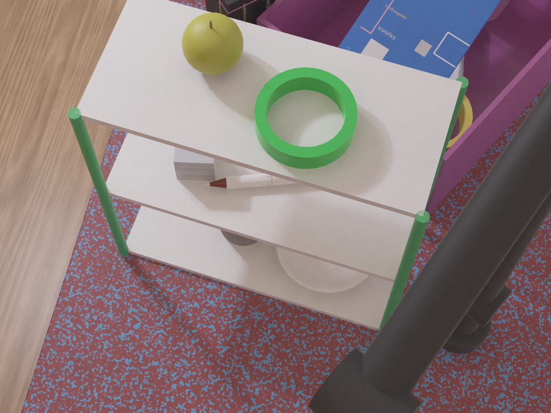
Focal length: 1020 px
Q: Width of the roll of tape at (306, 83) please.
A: 97 millimetres
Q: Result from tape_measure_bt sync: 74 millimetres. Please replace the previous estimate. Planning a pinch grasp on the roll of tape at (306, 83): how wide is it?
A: 74 millimetres
